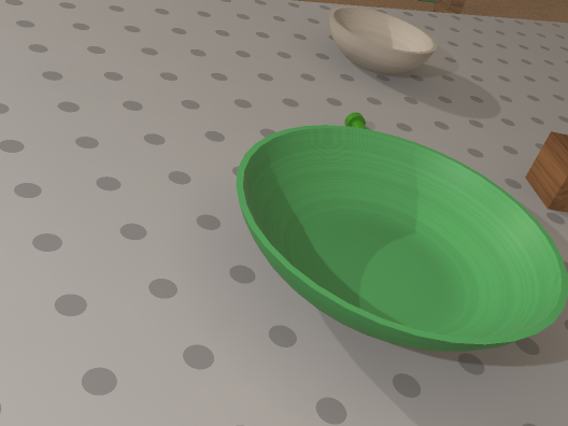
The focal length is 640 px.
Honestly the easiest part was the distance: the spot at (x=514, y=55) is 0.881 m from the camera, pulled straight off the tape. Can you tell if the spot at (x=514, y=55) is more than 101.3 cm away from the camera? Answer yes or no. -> no
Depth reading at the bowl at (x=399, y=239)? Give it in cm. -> 43.4
